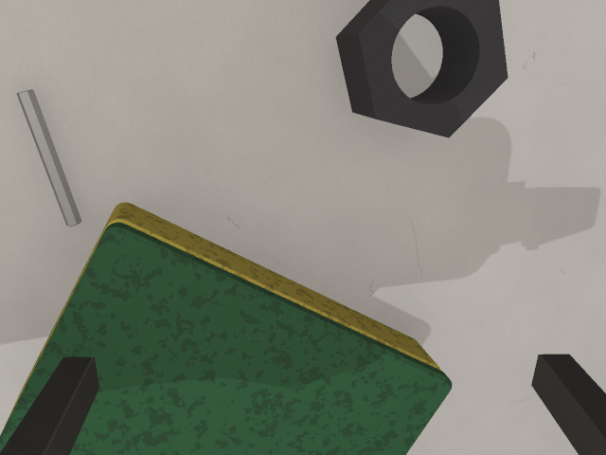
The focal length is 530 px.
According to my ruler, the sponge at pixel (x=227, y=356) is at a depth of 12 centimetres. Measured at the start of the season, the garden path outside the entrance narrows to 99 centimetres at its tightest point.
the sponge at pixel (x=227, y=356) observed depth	12 centimetres
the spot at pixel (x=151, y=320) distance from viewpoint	11 centimetres
